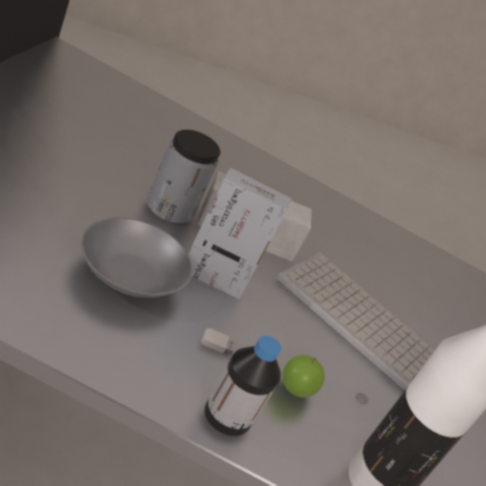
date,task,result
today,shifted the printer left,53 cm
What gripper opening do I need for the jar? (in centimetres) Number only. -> 7.9
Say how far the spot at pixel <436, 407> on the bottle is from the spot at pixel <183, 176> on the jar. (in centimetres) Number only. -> 55.2
